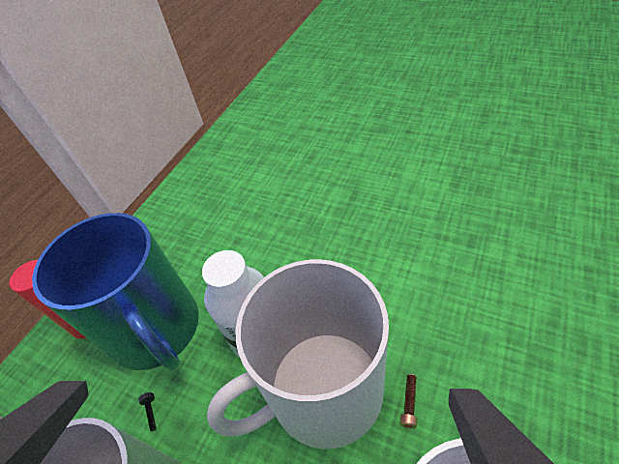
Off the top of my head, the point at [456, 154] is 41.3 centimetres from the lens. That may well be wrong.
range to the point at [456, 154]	48.3 centimetres
